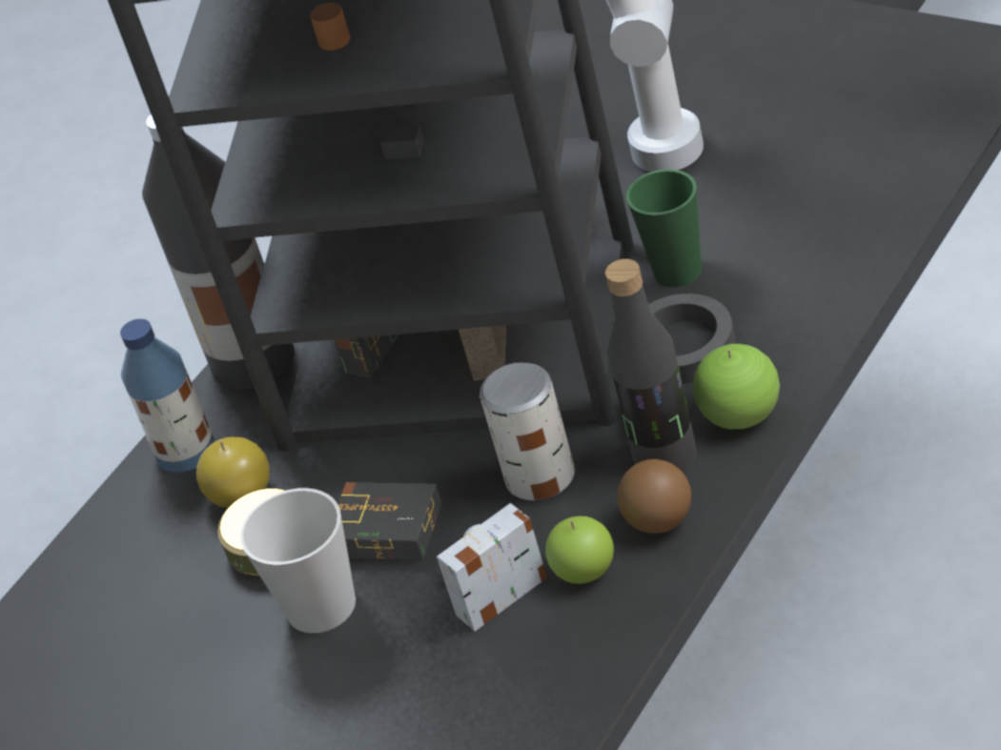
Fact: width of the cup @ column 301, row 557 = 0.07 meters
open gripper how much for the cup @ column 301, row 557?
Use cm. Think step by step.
Physical span ≈ 7.0 cm (given)
So the width is 7.0 cm.
